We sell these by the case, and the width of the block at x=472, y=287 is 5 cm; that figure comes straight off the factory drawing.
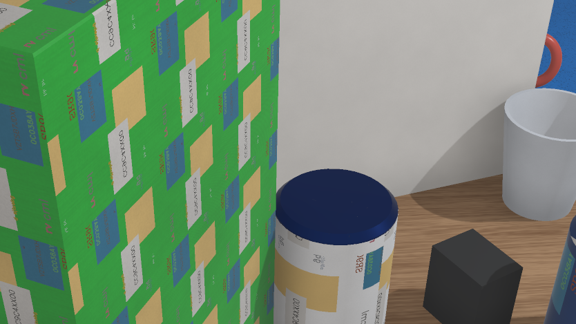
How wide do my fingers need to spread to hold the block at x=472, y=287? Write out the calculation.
Real span ≈ 5.0 cm (given)
No estimate is needed, so the answer is 5.0 cm.
